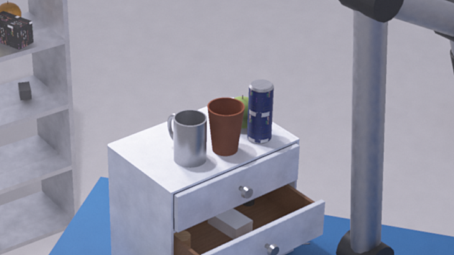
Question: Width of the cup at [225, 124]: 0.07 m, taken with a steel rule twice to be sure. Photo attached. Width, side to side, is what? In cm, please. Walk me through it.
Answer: Real size = 7.0 cm (as stated)
Answer: 7.0 cm
